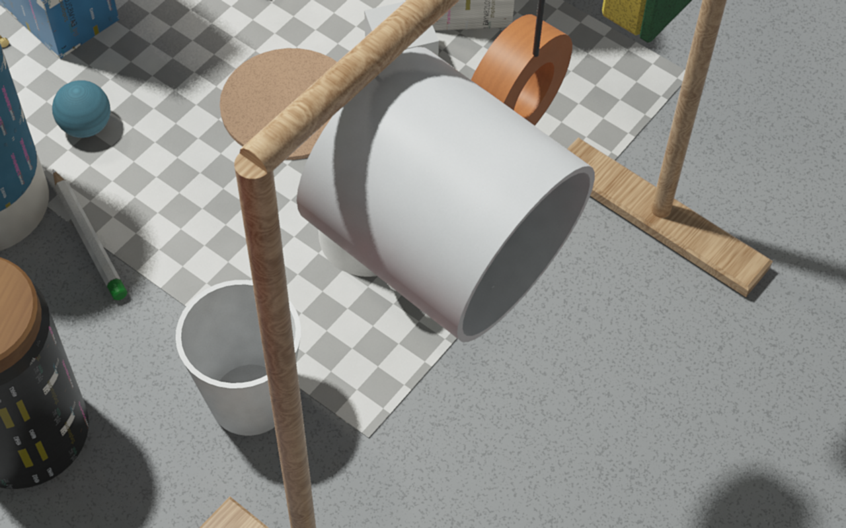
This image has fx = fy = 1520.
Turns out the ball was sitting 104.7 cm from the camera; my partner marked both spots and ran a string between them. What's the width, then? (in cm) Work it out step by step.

Distance ≈ 104.7 cm (given)
Endpoints: (55, 95), (107, 121)
Apparent size = √((107 - 55)² + (121 - 95)²) = 58 px
Physical size = distance × apparent size / focal length = 104.7 × 58 / 1520 = 4.0 cm
